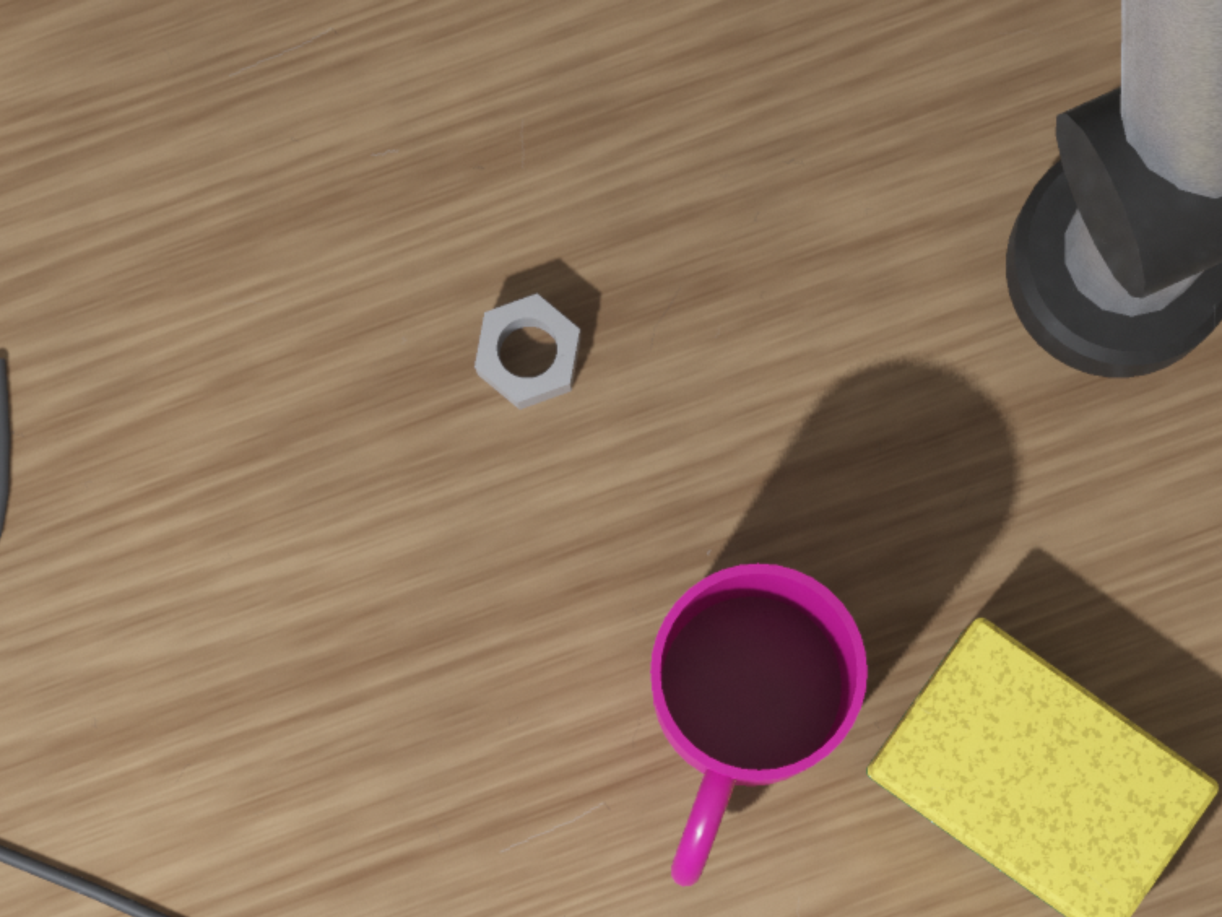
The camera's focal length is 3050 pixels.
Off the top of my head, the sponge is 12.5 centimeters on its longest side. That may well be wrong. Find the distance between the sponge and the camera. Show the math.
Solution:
Physical size ≈ 9.6 cm
Edge pixels: (919, 692), (1164, 866)
Size in the image = √((1164 − 919)² + (866 − 692)²) = 301 px
Depth = focal length × physical size / size in the image = 3050 × 9.6 / 301 = 97.3 cm
